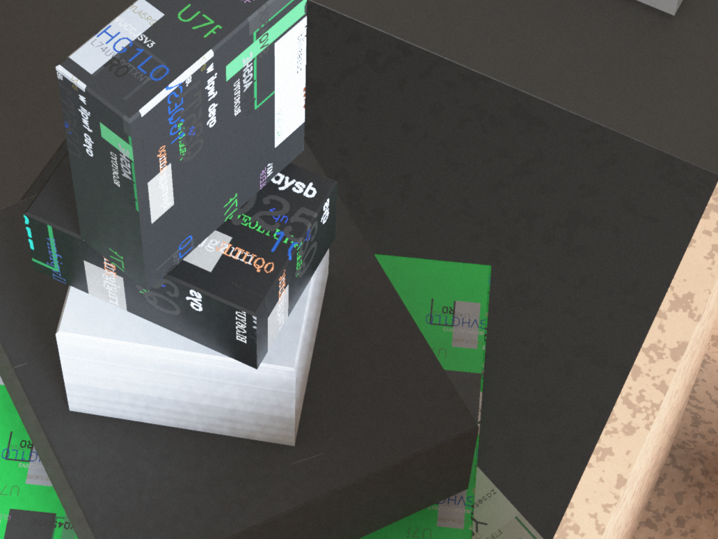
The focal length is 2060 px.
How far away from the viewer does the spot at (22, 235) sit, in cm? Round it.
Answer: 73
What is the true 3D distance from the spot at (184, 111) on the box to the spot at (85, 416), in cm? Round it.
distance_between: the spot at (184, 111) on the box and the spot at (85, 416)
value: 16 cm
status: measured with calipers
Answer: 16
